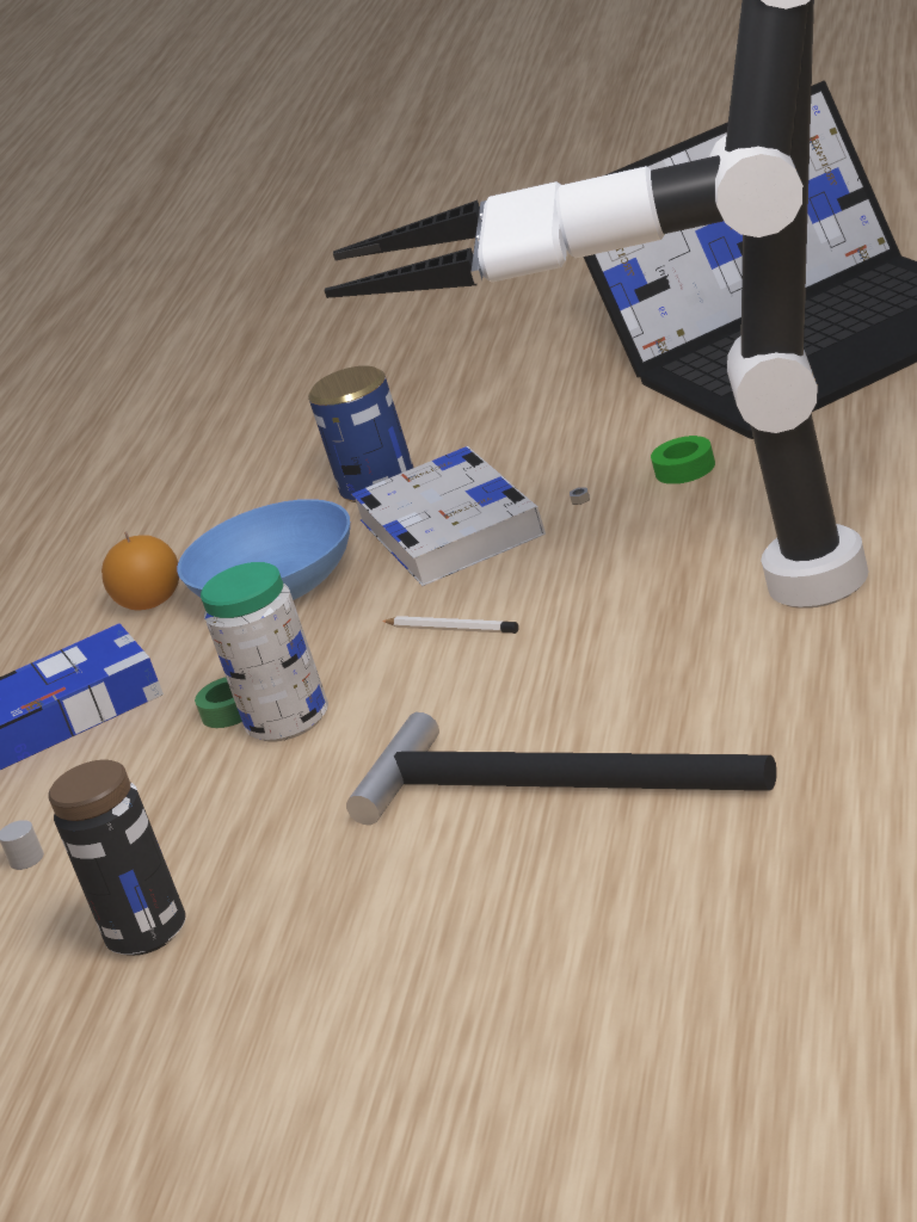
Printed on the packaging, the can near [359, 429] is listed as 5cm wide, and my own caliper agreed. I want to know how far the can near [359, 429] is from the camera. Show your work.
Physical size = 5.0 cm, as given
Edges: (324, 443), (398, 419)
Size in pixels = sqrt((398 - 324)^2 + (443 - 419)^2) = 78 px
Focal length ≈ 2500 px
Distance from the camera = focal length * physical size / size in pixels = 2500 * 5.0 / 78 = 160.3 cm
